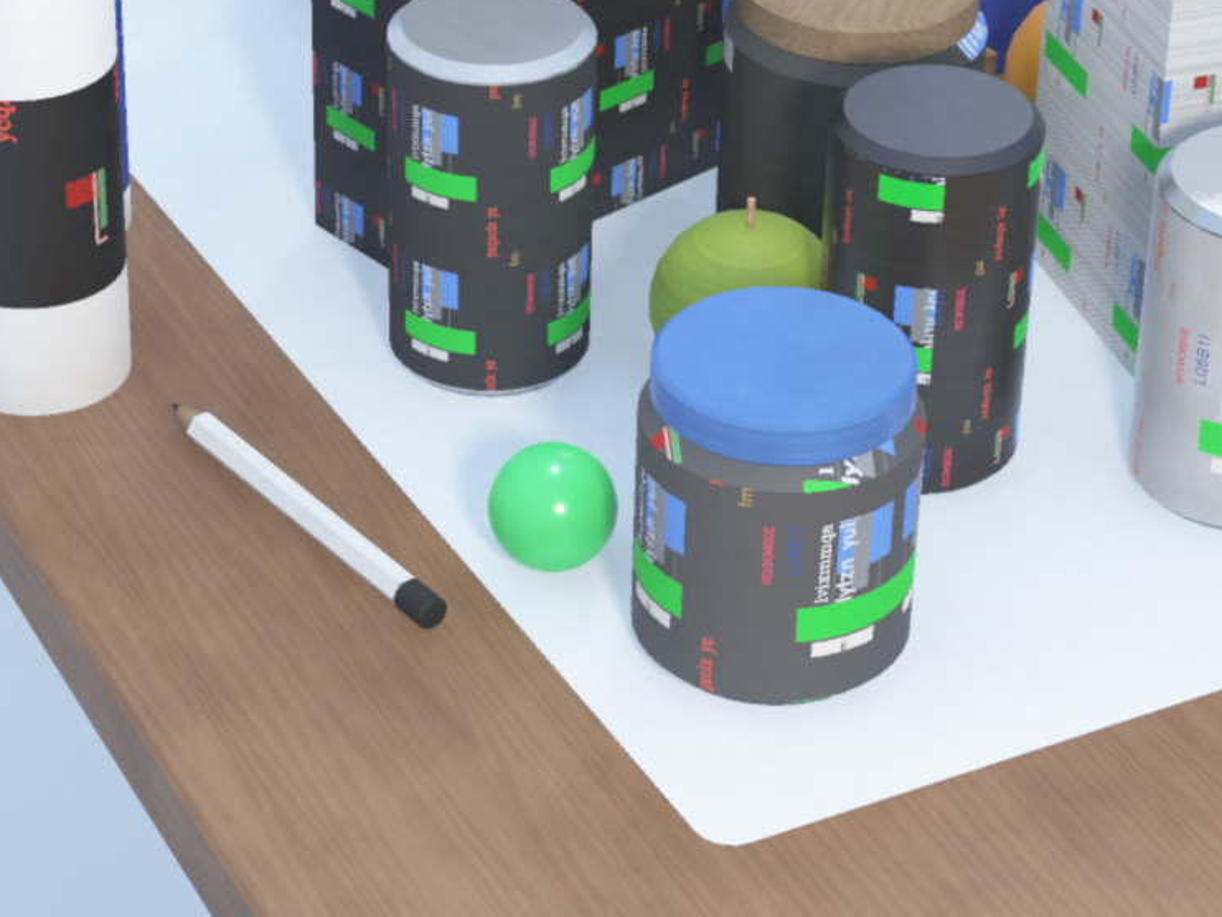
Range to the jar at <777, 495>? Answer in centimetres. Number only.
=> 116.9
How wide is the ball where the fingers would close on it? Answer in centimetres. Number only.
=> 3.9
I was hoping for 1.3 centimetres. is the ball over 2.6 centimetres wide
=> Yes
